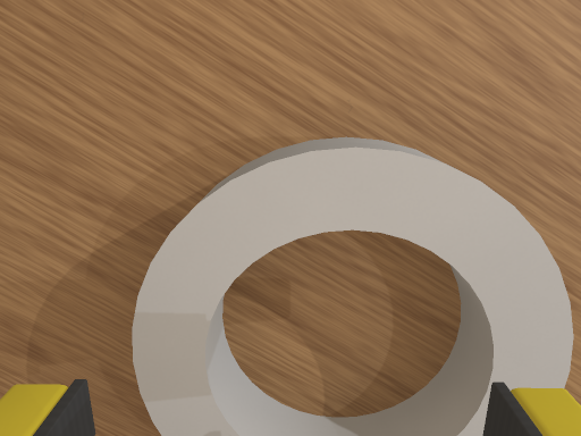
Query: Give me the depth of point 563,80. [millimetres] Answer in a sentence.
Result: The camera is 111mm from point 563,80.
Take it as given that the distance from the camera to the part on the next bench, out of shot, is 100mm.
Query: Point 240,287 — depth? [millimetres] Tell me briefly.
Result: Close to 132mm.
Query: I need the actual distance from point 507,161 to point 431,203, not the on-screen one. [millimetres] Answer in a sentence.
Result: The distance is about 37mm.
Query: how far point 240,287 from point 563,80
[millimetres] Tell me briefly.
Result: ~108mm
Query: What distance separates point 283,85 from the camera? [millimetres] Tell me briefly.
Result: Close to 114mm.
